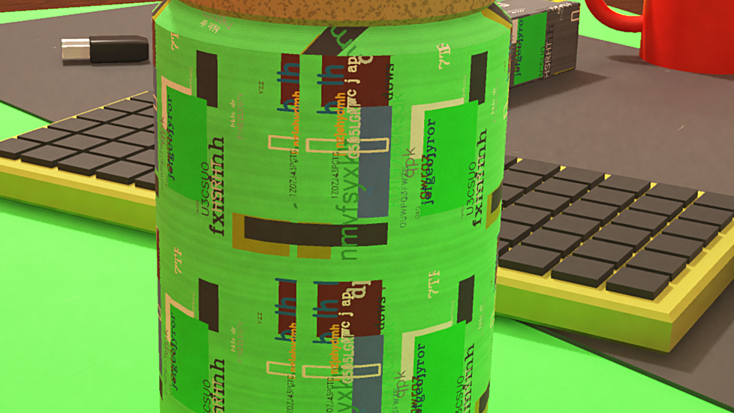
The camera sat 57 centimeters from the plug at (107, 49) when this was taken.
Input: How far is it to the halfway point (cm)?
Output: 28.5 centimeters.
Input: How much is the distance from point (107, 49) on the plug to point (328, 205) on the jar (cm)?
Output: 35.6 centimeters.
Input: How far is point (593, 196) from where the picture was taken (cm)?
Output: 39.4 centimeters.
